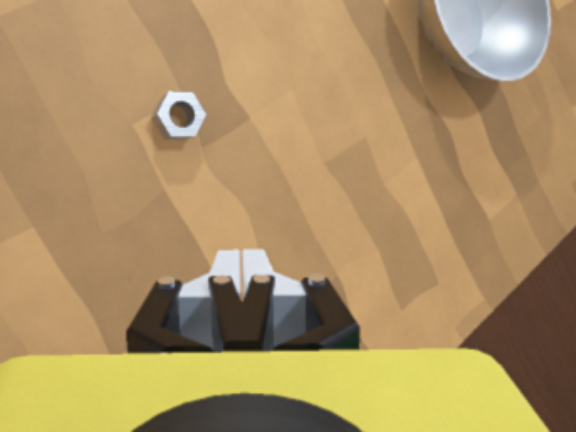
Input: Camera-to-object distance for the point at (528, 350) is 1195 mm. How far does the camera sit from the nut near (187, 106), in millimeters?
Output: ~241 mm
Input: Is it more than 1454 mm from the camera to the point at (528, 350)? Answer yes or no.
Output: no
